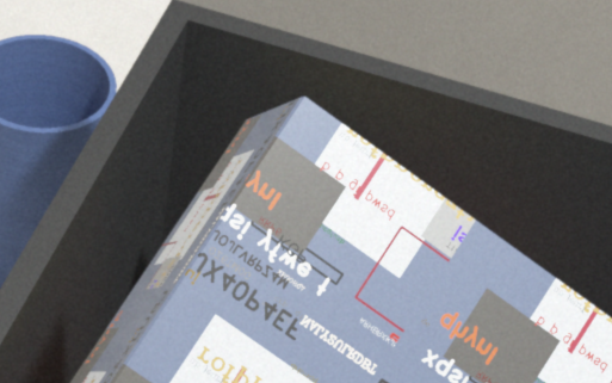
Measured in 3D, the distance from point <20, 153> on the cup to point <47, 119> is 66 mm.
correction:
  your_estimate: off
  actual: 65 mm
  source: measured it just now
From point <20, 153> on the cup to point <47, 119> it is 65 mm.
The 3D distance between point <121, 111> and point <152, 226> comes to 103 mm.
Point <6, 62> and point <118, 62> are 171 mm apart.
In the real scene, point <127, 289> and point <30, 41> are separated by 164 mm, point to point.
